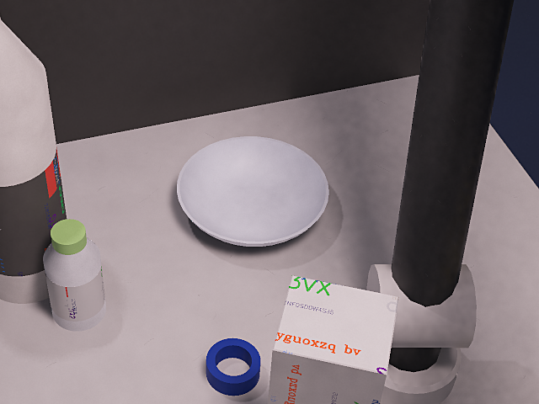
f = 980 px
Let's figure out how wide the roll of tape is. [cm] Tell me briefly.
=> About 4.6 centimetres across.
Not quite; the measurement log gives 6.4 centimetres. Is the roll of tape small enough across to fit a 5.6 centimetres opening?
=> No.
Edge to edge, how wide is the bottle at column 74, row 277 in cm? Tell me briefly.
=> 6.6 centimetres wide.
